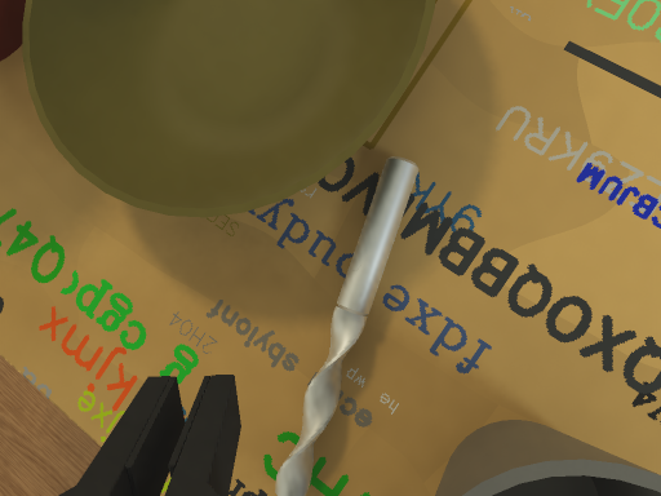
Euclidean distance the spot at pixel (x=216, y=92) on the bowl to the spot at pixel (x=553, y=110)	13.2 cm
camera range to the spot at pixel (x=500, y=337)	17.2 cm
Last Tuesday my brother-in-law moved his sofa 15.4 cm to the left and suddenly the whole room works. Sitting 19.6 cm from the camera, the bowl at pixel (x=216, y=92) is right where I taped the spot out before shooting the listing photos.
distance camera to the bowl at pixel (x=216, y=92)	19.6 cm
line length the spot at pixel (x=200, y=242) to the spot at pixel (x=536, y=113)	13.6 cm
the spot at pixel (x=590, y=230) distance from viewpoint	16.6 cm
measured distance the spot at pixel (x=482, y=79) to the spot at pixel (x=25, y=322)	21.2 cm
